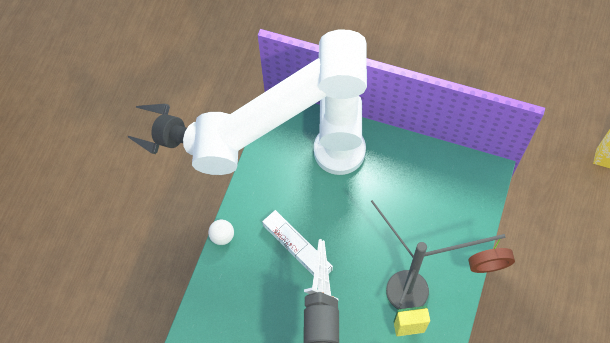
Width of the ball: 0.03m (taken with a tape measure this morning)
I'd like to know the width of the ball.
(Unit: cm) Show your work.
Real size: about 3.0 cm (from the question)
So the width is 3.0 cm.
